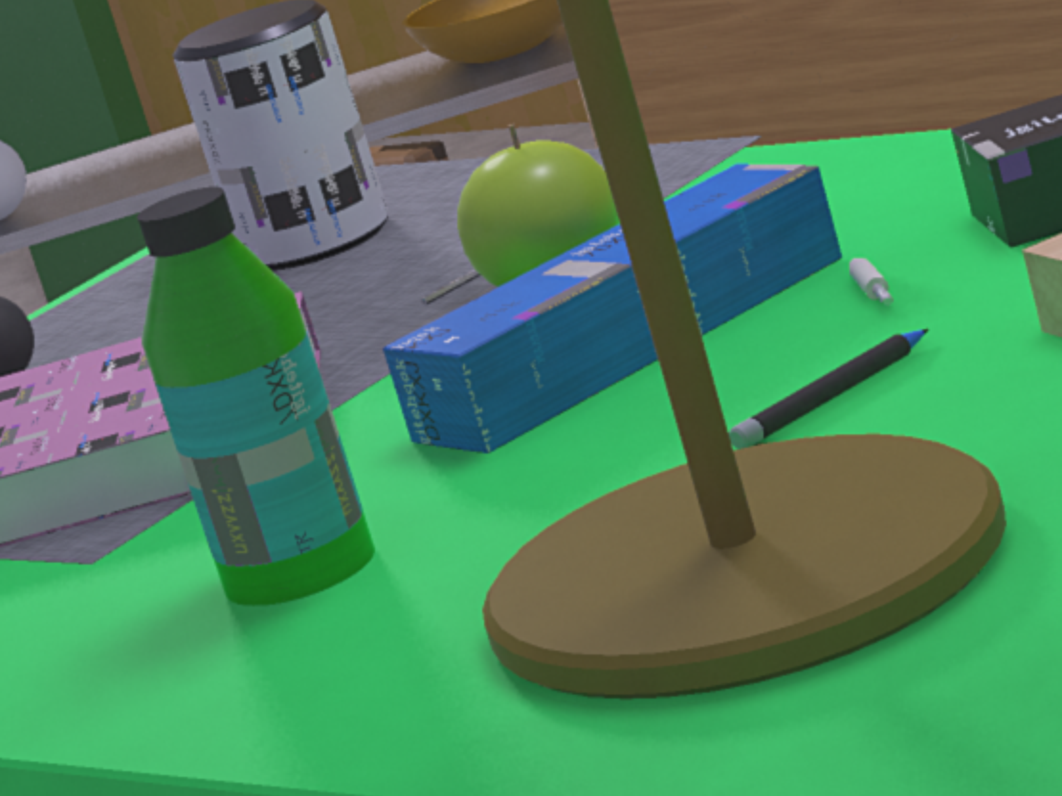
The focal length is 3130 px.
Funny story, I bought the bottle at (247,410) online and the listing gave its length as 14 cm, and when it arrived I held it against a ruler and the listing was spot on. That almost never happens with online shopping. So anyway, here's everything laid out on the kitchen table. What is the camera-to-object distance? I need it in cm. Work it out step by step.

Physical size ≈ 14.0 cm (as stated)
Edges: (178, 194), (307, 596)
Size in pixels = √((307 - 178)² + (596 - 194)²) = 422 px
Depth = focal length · physical size / size in pixels = 3130 · 14.0 / 422 = 103.8 cm
